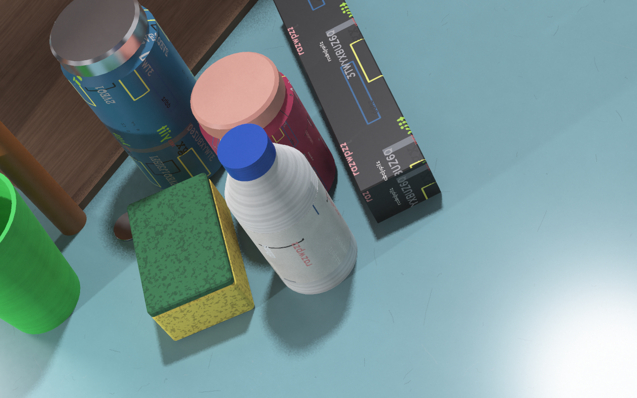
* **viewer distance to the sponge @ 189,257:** 79.3 cm
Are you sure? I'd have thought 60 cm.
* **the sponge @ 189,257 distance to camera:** 79.3 cm
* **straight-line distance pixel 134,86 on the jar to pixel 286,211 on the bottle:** 13.2 cm
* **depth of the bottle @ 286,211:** 72.5 cm
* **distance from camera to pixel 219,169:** 87.6 cm
